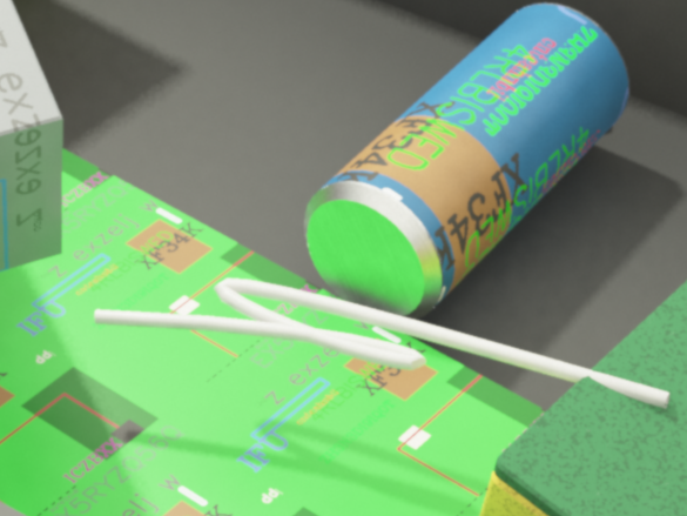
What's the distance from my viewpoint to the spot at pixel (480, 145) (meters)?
About 0.76 m.

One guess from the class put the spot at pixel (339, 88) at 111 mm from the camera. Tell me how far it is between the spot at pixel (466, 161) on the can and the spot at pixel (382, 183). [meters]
About 0.033 m.

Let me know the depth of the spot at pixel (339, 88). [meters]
About 0.872 m.

